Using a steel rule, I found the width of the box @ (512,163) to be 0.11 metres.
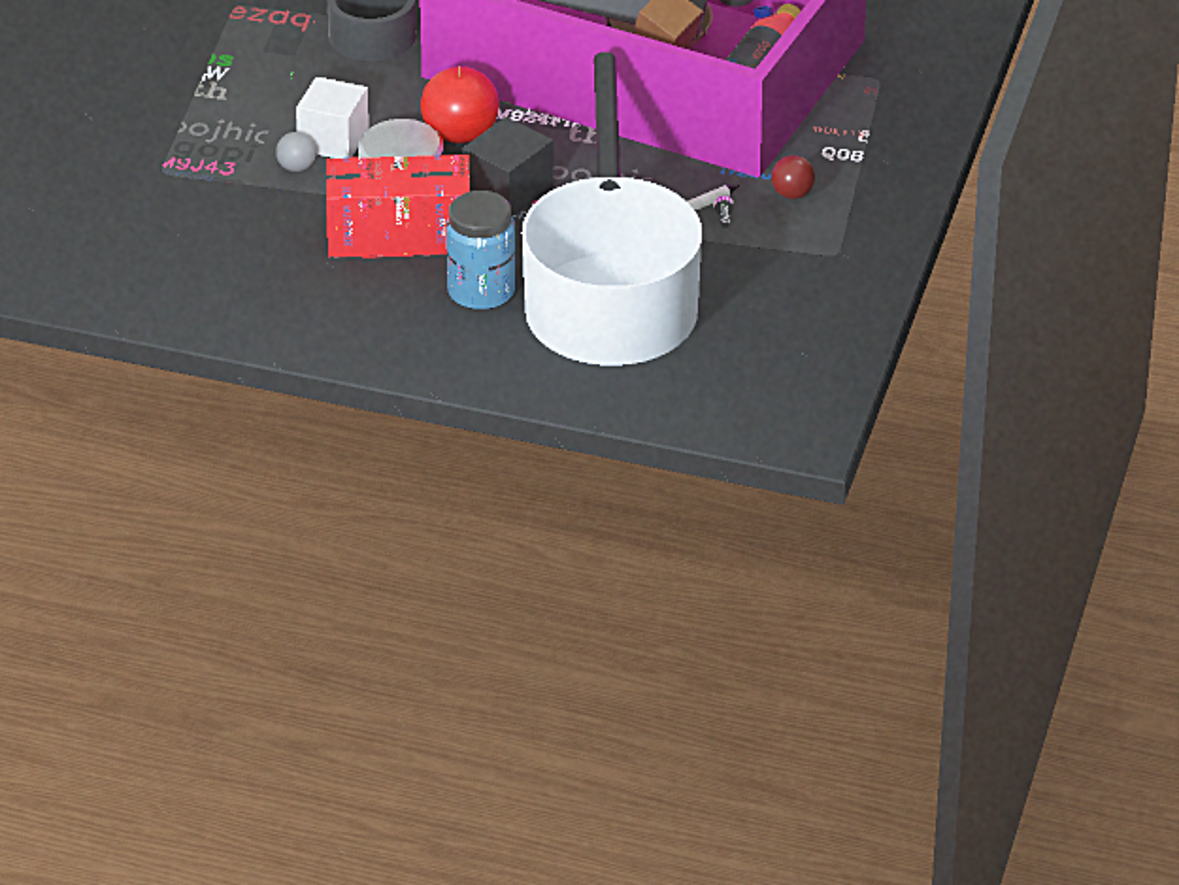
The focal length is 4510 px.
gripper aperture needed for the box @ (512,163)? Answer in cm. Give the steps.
Actual span ≈ 11.0 cm, as given
No estimate is needed, so the answer is 11.0 cm.
